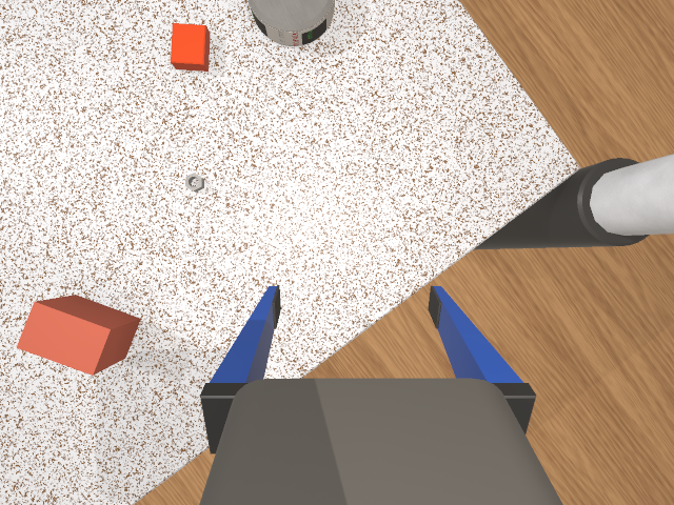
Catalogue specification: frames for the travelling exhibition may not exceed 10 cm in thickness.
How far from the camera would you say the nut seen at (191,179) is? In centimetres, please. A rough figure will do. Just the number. 39
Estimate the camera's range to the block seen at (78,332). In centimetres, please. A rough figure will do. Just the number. 34
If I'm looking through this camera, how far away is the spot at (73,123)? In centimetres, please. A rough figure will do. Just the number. 39
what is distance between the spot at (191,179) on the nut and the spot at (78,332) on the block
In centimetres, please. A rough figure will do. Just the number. 17
